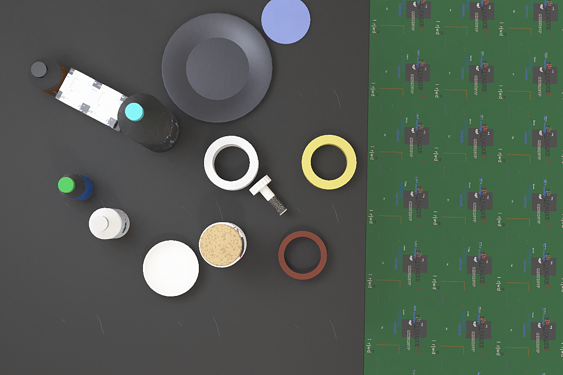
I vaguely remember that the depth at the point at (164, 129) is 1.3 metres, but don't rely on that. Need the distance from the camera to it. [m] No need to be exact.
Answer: 1.5 metres.
